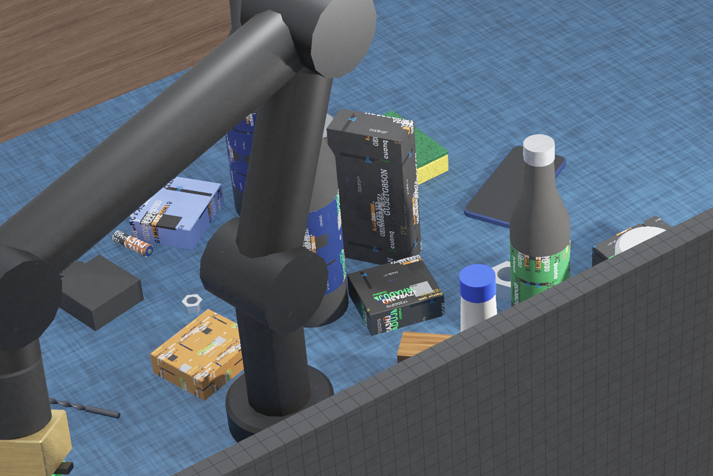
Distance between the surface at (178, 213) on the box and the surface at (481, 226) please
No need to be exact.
Approximately 1 foot.
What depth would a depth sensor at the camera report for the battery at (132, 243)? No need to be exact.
7 feet, roughly.
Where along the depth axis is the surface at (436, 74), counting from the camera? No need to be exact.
It's roughly 8 feet from the lens.
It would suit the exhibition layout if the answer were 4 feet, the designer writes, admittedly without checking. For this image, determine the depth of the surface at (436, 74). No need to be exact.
8 feet, roughly.
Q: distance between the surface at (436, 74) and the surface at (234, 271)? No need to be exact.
Approximately 2 feet.
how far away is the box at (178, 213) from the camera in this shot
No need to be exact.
I'd say 7 feet.
